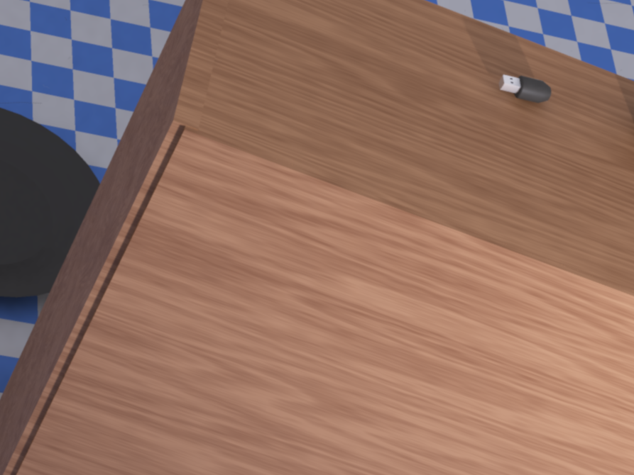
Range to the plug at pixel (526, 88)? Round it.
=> 6 feet
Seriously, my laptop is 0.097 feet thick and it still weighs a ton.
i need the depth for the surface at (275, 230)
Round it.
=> 5 feet
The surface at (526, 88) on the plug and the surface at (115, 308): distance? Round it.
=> 1 foot
